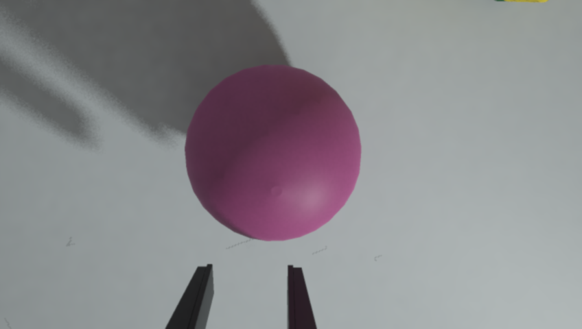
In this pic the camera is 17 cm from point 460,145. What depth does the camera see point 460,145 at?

17 cm.

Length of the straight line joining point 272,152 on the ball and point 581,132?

Roughly 14.1 cm.

